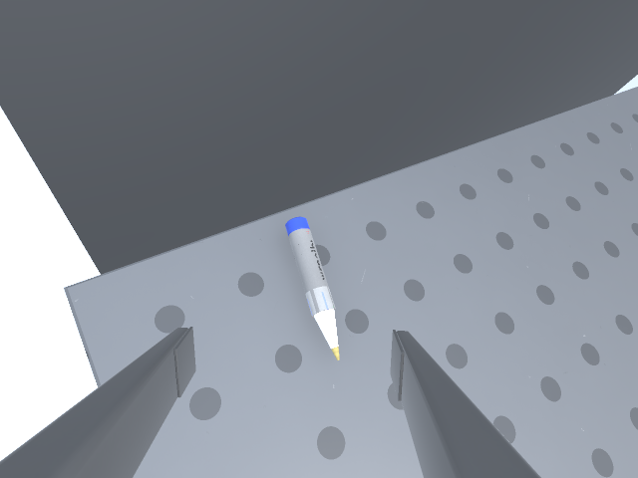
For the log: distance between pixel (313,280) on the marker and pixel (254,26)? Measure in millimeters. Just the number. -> 284
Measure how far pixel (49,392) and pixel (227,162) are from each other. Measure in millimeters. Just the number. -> 616
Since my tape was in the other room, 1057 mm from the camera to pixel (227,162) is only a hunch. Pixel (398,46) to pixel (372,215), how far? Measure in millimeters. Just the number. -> 344
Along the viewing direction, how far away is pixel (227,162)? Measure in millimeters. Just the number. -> 561
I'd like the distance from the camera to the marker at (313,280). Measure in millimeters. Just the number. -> 242
